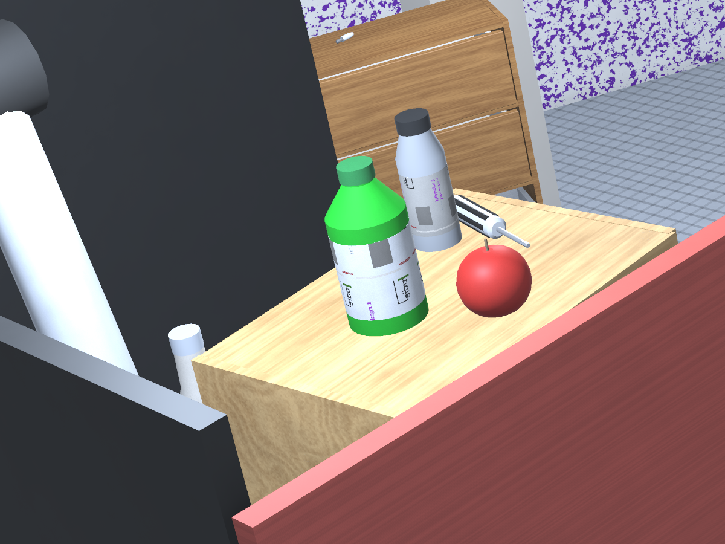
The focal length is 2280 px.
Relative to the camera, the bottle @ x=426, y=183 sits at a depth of 2 m.
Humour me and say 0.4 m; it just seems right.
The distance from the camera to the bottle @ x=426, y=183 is 2 m.
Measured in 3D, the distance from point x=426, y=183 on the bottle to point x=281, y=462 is 0.3 m.
